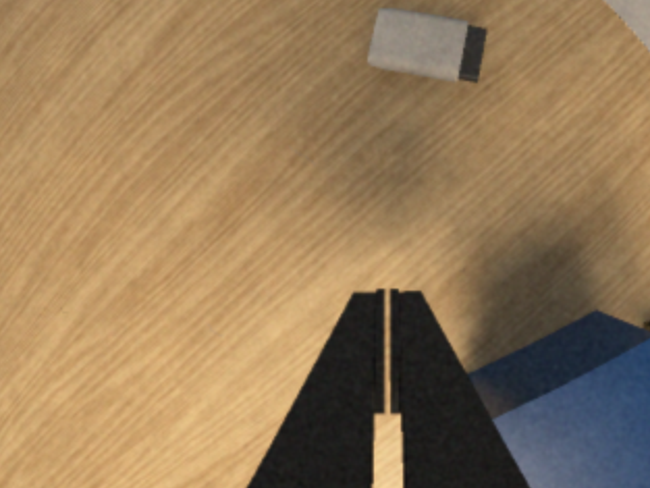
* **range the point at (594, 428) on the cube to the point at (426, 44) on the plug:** 13 cm
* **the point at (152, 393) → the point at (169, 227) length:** 7 cm
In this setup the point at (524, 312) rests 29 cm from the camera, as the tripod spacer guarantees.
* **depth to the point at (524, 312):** 29 cm
